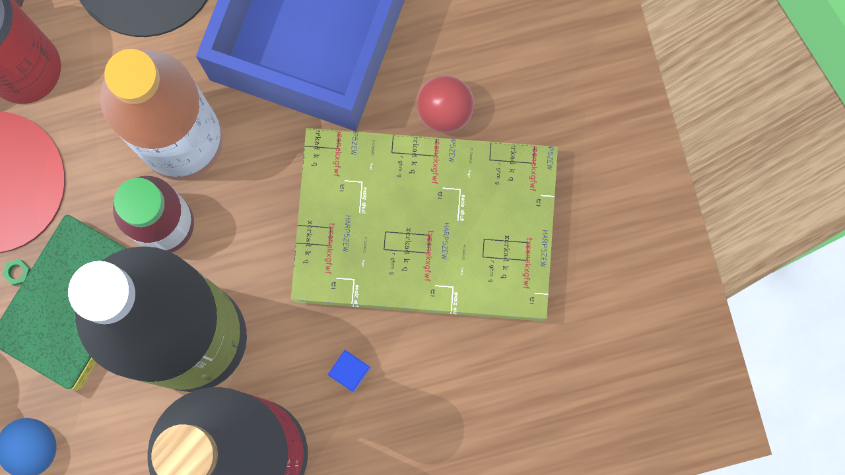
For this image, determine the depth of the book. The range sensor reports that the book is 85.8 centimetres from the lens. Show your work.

Depth ≈ 85.8 cm (given)
Answer: 85.8 cm
